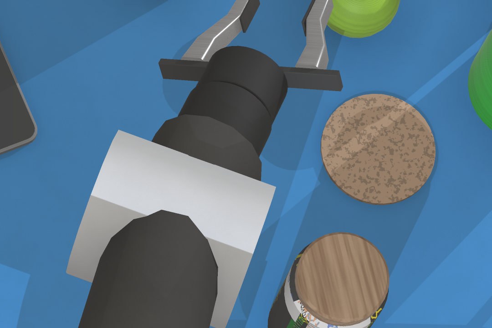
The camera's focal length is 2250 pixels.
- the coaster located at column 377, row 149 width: 9 centimeters
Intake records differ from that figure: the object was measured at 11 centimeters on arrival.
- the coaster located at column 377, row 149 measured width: 11 centimeters
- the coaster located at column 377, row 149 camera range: 216 centimeters
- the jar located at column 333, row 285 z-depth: 193 centimeters
